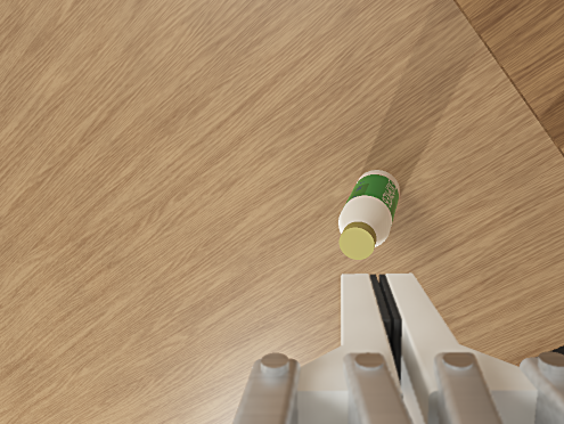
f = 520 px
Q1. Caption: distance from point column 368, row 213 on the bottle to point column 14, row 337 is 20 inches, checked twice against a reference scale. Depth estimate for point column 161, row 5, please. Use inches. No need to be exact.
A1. 17 inches.

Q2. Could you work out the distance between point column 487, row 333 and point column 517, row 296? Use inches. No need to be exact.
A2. 2 inches.

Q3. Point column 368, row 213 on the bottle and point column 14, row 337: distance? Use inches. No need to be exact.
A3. 20 inches.

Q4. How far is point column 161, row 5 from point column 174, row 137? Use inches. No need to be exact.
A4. 4 inches.

